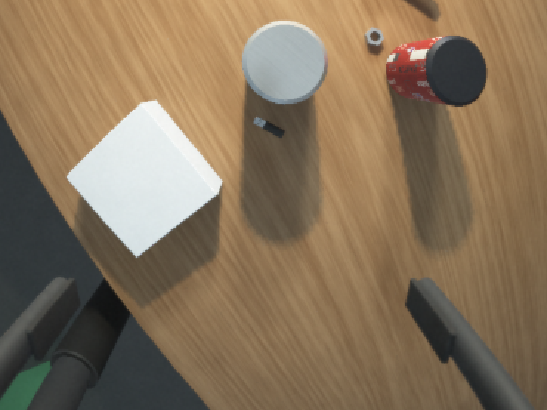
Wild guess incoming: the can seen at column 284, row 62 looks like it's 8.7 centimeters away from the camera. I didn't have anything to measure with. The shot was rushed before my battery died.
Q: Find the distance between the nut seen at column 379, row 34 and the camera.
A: It's about 39.9 centimeters away.
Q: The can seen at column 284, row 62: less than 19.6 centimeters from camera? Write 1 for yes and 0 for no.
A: 0
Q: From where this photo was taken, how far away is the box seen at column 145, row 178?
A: About 39.1 centimeters from the camera.
